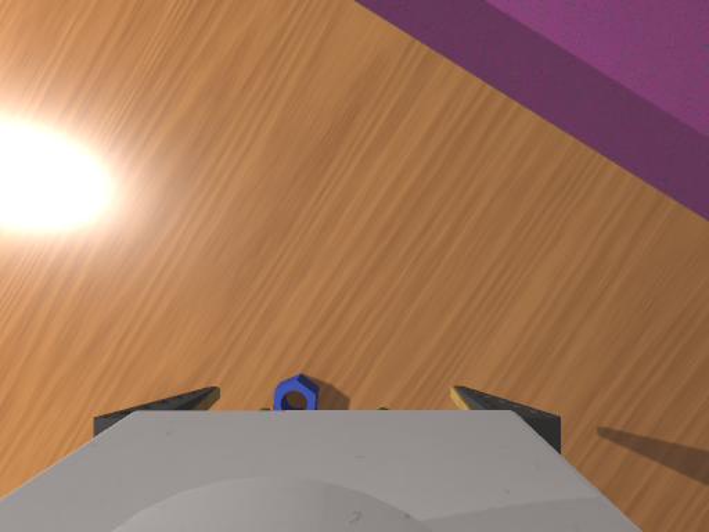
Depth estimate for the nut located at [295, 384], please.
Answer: The depth is 276 millimetres.
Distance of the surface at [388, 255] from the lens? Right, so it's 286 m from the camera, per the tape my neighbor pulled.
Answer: About 286 millimetres, going by the photo. Is 286 m a typo?
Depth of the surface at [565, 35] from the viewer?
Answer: Roughly 906 millimetres from the viewpoint.
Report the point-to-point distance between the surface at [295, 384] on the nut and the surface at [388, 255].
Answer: Approximately 122 millimetres.
